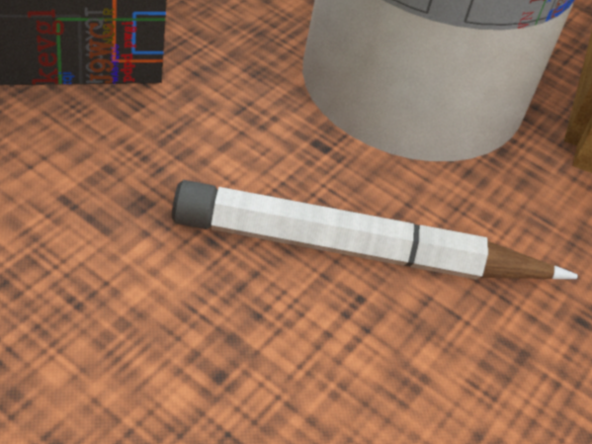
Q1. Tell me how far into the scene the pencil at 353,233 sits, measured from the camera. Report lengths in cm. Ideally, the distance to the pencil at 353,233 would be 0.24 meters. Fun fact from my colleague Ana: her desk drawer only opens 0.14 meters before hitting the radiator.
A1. ~20 cm.

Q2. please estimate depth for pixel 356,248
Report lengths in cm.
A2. ~20.1 cm.

